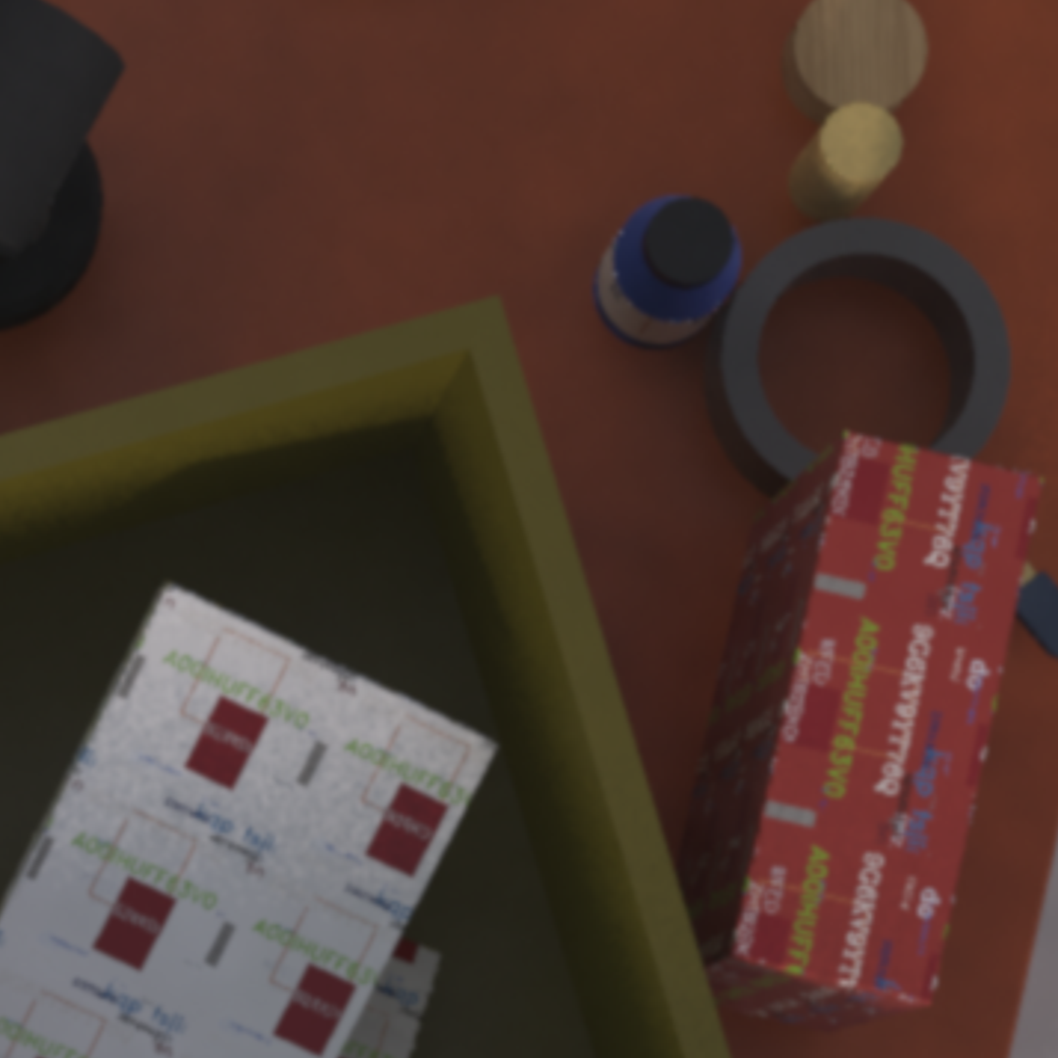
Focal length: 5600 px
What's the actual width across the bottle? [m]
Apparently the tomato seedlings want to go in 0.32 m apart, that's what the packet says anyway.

0.04 m

